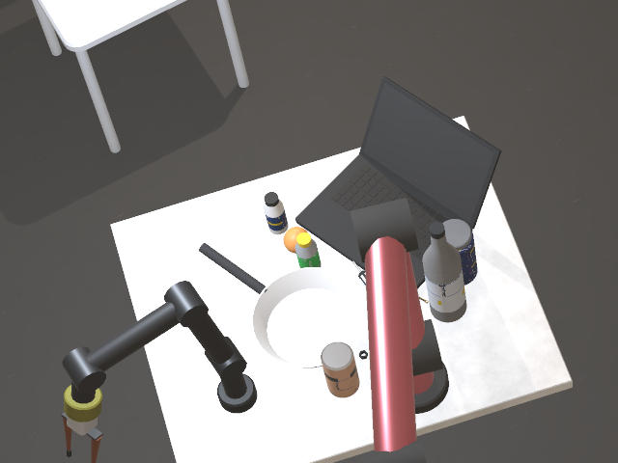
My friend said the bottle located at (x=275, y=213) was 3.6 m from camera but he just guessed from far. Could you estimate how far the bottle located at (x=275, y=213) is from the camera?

4.54 m

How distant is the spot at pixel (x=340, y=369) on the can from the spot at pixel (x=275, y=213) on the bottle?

0.43 m

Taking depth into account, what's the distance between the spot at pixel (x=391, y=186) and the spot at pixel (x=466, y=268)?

0.3 m

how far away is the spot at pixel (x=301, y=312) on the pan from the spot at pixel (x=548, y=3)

1.57 m

